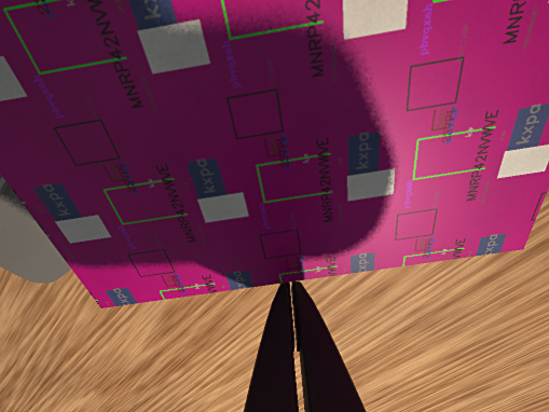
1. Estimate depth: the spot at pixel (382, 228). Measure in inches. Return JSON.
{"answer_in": 4.8}
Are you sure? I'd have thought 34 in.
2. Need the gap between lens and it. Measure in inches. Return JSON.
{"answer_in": 4.8}
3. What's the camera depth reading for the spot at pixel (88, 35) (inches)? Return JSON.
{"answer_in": 3.1}
